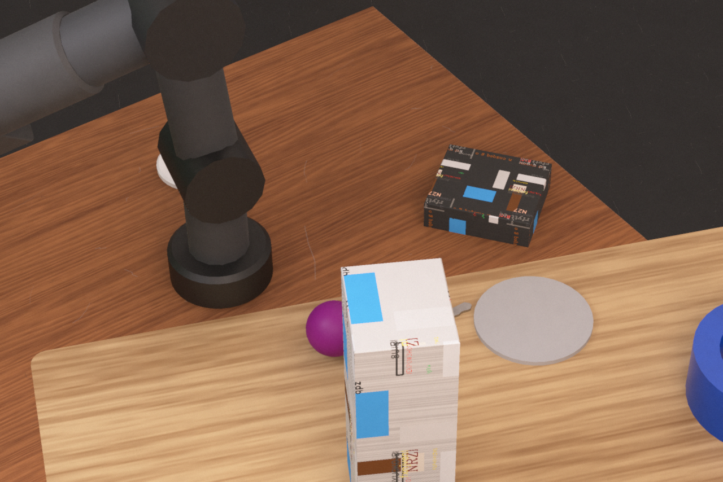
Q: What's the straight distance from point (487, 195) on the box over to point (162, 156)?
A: Roughly 27.4 cm.
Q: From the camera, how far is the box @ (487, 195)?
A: It's roughly 137.7 cm from the lens.
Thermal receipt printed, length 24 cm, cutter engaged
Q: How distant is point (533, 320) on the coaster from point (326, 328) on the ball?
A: Straight line: 16.6 cm.
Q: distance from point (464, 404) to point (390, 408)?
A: approx 19.5 cm
